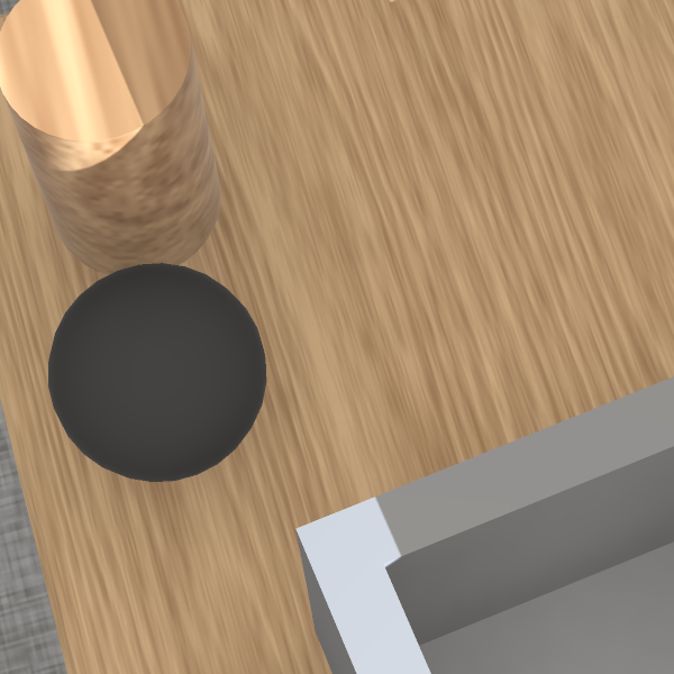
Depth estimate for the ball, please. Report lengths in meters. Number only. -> 0.386
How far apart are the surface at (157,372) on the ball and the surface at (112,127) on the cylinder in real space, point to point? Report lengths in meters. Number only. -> 0.046
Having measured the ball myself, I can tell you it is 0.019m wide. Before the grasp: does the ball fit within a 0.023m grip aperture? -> yes
